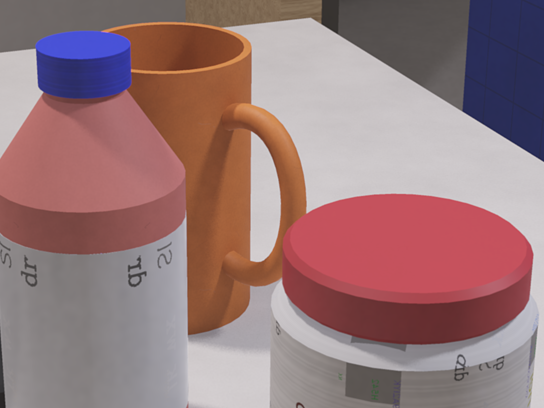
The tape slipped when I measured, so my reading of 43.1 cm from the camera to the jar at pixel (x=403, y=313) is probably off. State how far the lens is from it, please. Estimated at 37.3 cm.
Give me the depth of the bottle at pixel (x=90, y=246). 45.9 cm or so.
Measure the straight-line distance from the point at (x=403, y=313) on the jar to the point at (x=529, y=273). Around 4.1 cm.
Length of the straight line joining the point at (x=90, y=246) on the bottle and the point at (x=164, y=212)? My estimate is 2.7 cm.
